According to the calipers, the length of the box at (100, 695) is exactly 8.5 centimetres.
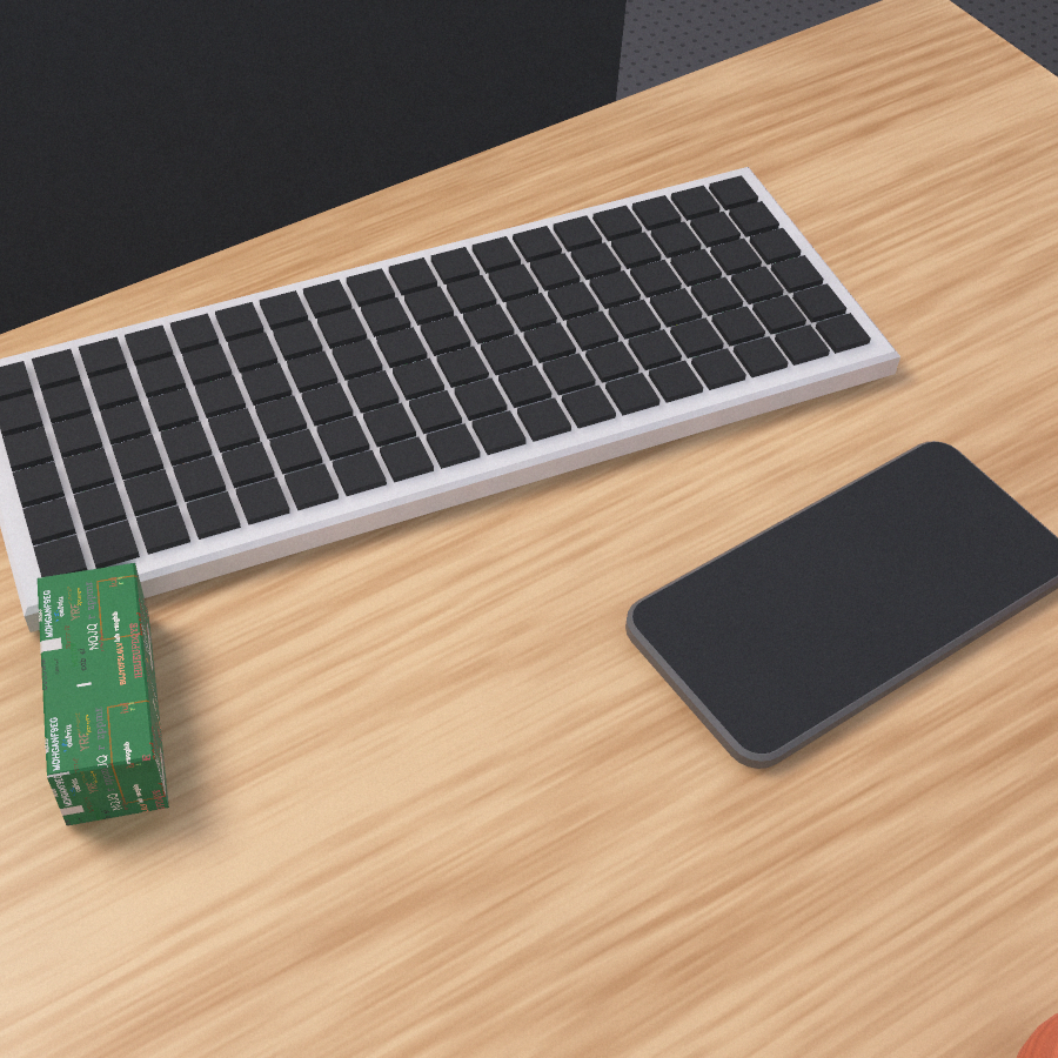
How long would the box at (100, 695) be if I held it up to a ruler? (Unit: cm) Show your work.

True size = 8.5 cm (your figure)
Answer: 8.5 cm
